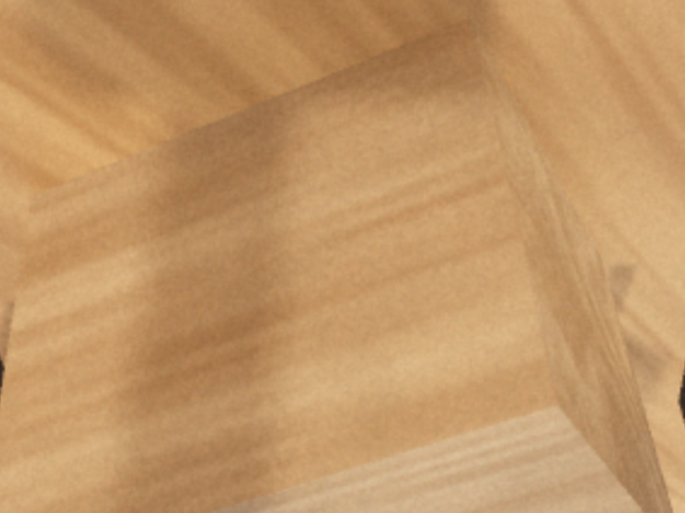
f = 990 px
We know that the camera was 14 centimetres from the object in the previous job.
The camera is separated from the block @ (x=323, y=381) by 9 centimetres.
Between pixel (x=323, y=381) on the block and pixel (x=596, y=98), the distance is 5 centimetres.
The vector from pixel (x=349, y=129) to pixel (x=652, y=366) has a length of 10 centimetres.
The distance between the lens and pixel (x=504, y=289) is 9 centimetres.
